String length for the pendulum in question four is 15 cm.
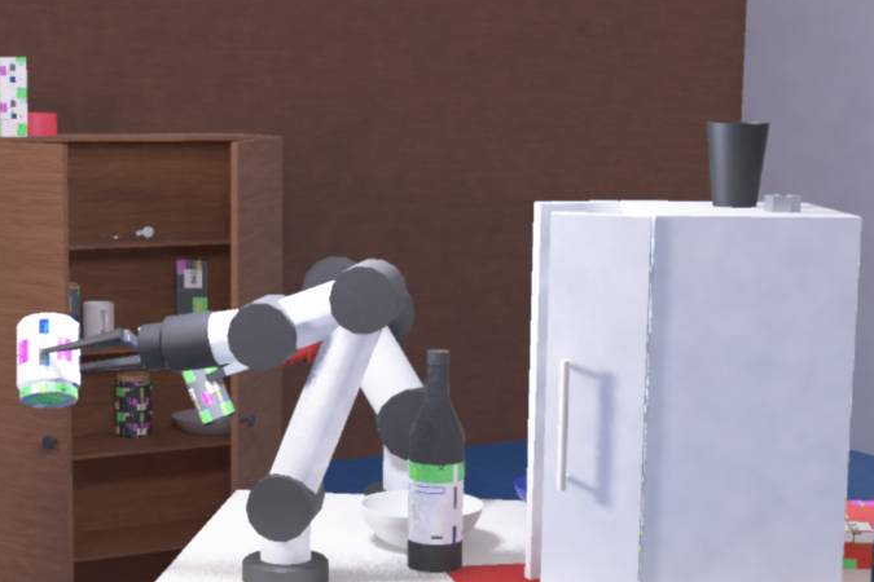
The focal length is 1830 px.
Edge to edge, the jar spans 8 cm.
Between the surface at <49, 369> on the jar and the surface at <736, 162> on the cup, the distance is 93 cm.
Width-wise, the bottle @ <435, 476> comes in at 7 cm.
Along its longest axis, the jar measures 13 cm.
